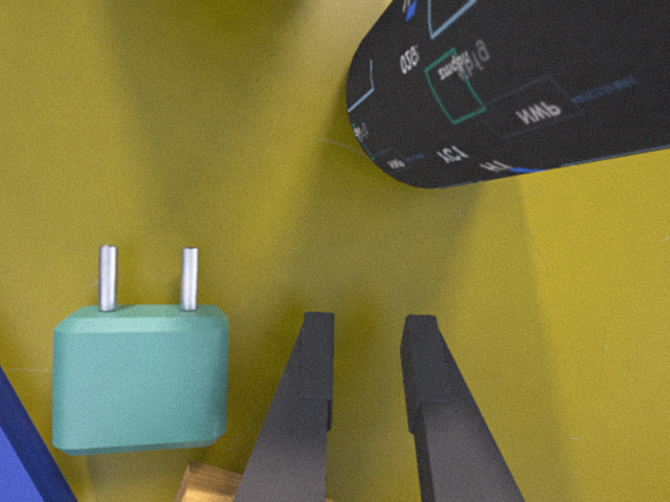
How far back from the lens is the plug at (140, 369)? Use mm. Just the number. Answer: 102
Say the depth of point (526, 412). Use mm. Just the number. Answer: 156
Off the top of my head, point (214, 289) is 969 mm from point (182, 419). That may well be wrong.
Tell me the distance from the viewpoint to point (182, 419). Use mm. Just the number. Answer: 105
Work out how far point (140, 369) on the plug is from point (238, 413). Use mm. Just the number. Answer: 39
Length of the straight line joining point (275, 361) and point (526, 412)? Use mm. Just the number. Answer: 86
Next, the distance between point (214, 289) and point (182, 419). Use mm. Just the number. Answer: 37
